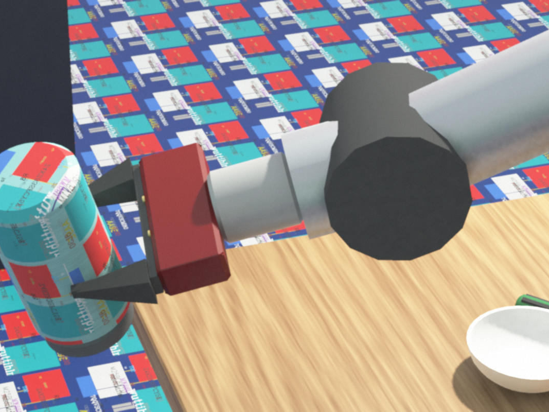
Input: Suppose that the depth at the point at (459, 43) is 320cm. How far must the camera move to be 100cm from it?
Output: It works out to 220cm.
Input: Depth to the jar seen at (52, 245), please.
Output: 103cm from the camera.
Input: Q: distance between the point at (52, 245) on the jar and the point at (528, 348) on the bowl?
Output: Straight line: 44.5cm.
